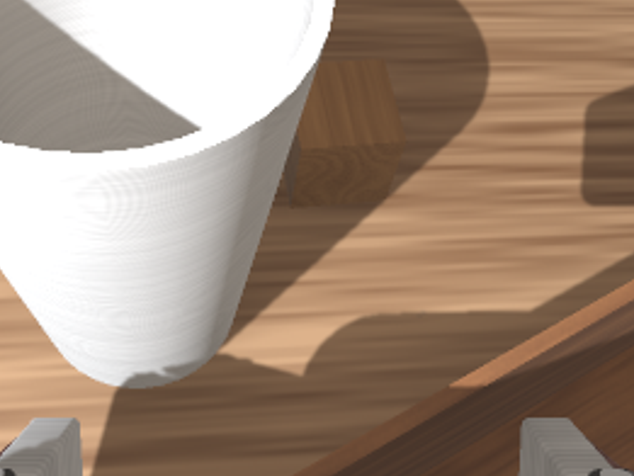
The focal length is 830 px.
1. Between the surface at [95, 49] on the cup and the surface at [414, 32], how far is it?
Approximately 13.7 cm.
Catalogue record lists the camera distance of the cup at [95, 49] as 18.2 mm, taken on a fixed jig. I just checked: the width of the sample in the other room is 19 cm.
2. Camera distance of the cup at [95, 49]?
Roughly 18.2 cm. The 18.2 mm figure must have the wrong number or unit.
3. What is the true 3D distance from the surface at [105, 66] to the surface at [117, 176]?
It comes to 8.3 cm.
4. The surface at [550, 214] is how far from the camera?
25.7 cm, roughly.
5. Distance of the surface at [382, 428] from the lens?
It's about 13.1 cm away.
